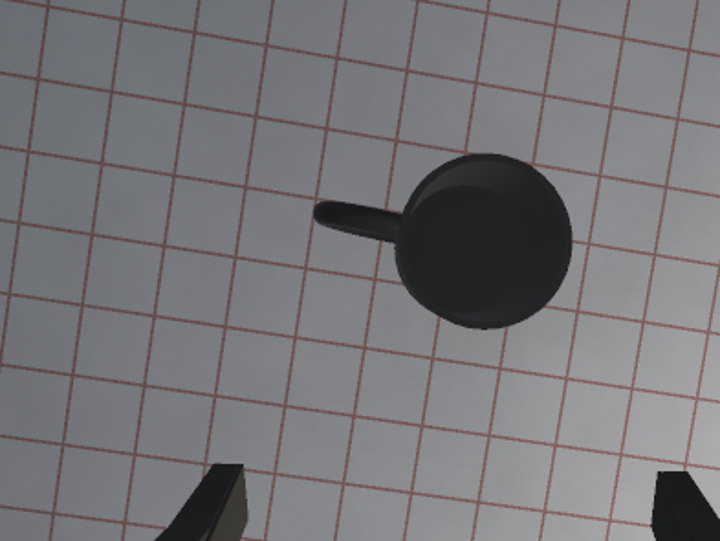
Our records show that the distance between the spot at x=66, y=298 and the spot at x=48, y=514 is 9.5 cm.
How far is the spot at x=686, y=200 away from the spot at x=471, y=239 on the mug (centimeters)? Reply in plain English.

The segment joining the spot at x=471, y=239 on the mug and the spot at x=686, y=200 has a length of 9.9 cm.

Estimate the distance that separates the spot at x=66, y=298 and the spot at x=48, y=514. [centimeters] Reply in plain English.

Taking depth into account, the spot at x=66, y=298 and the spot at x=48, y=514 are 9.5 cm apart.

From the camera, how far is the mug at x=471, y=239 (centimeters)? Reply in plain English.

The camera is separated from the mug at x=471, y=239 by 37.6 cm.

